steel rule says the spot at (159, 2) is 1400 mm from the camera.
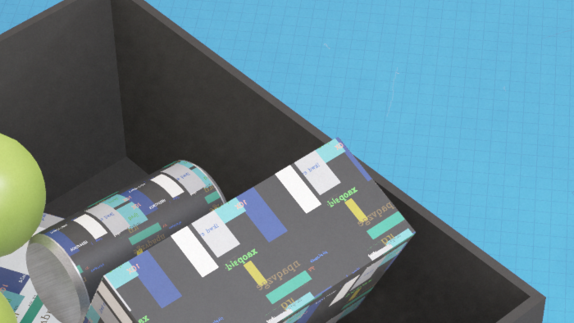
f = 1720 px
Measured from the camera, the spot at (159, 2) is 1400 mm away.
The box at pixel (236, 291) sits 912 mm from the camera.
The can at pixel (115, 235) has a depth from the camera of 1039 mm.
